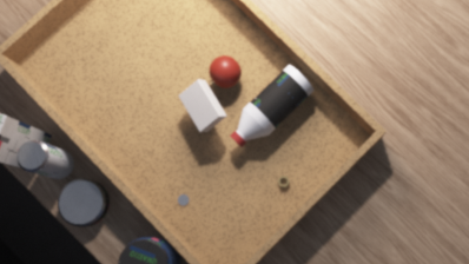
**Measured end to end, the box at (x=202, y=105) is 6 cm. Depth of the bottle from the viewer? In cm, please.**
91 cm

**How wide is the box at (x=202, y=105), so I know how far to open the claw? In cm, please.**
4 cm

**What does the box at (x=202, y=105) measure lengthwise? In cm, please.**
6 cm

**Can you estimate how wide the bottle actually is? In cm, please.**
4 cm

